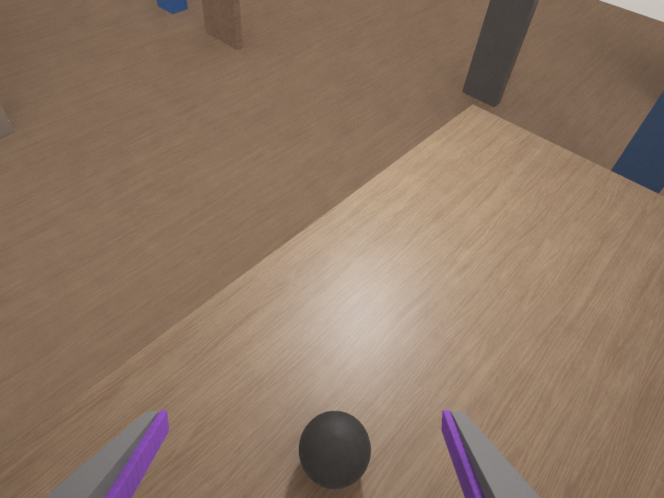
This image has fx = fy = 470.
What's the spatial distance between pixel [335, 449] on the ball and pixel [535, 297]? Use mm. Approximately 366 mm
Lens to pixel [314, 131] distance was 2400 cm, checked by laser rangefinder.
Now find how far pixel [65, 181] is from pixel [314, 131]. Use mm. Approximately 1160 mm
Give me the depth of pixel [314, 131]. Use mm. Roughly 2400 mm. The 2400 cm figure must have the wrong number or unit.
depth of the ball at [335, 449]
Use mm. Approximately 426 mm
